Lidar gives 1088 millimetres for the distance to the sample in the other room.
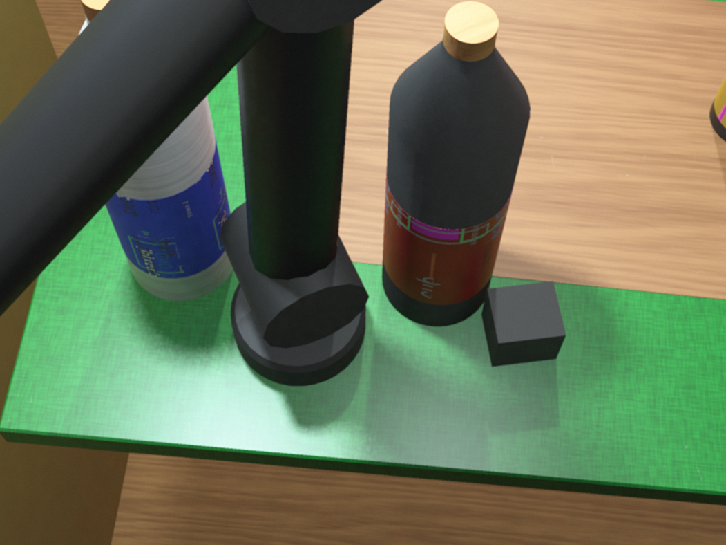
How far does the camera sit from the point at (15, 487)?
1251 millimetres
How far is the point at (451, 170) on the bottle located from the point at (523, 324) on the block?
194 millimetres
